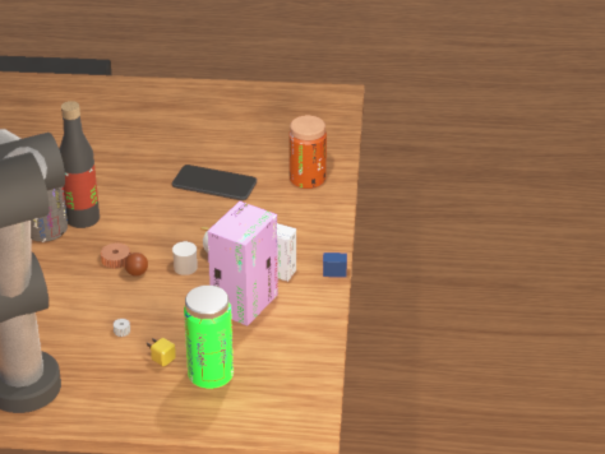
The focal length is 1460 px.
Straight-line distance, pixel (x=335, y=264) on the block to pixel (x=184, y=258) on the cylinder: 0.8 ft.
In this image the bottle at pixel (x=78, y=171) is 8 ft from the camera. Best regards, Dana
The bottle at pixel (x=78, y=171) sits 8 ft from the camera.
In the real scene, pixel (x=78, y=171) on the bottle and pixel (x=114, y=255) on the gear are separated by 0.5 ft, point to point.
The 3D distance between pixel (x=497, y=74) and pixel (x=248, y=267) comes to 7.3 ft.
